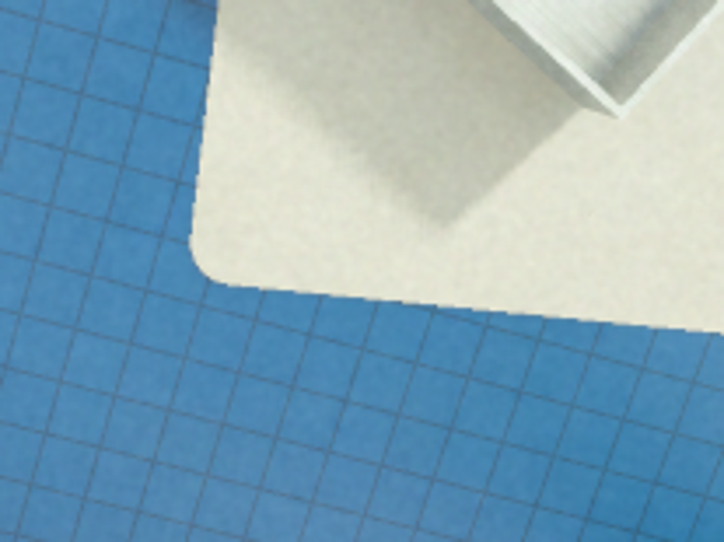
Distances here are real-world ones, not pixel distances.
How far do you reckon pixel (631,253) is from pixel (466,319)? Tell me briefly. About 0.047 m.
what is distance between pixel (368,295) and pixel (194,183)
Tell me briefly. I'd say 0.055 m.
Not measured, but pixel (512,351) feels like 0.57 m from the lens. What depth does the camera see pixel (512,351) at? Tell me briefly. About 0.365 m.
